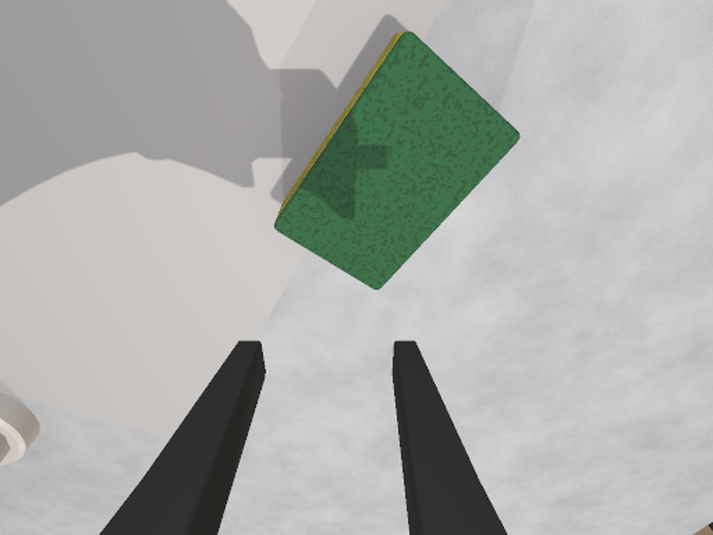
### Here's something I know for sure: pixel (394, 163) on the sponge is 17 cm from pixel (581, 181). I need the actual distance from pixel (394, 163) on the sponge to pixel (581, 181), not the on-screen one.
17 cm

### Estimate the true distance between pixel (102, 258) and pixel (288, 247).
Around 16.6 cm

